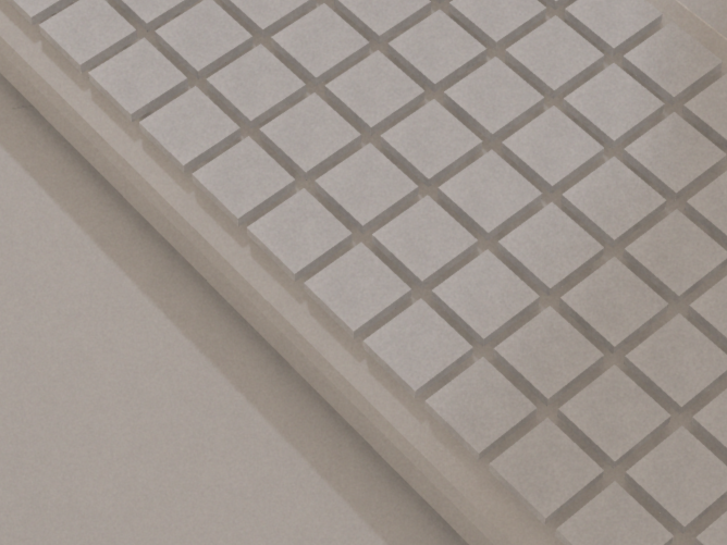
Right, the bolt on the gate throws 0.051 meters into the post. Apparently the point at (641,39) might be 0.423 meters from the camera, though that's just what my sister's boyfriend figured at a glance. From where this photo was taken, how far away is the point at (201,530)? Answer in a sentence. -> Its depth is about 0.397 meters.
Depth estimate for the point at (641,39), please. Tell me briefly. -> Approximately 0.452 meters.
